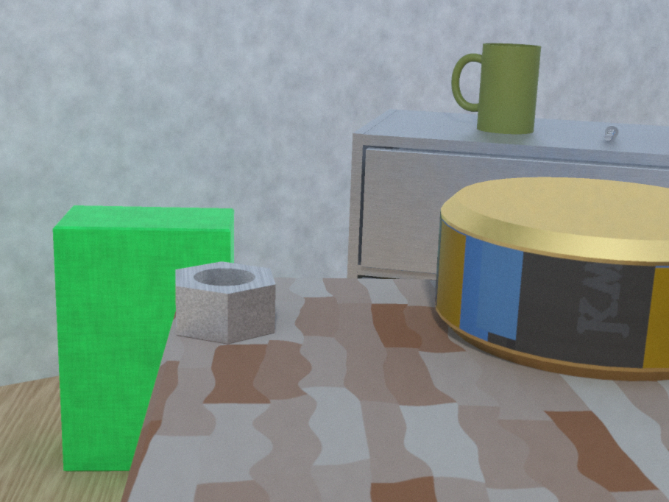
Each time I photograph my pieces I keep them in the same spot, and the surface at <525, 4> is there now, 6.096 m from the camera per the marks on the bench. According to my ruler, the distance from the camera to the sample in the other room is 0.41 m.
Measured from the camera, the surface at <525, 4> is 6.096 m away.
